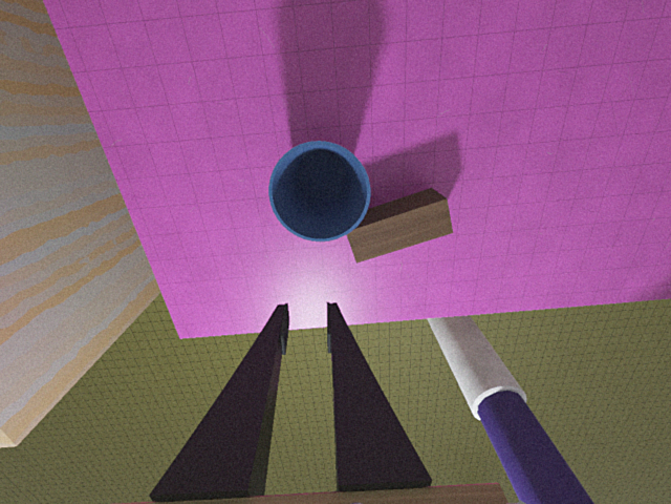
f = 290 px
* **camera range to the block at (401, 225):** 12.1 inches.
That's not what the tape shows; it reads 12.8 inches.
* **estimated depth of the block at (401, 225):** 12.8 inches.
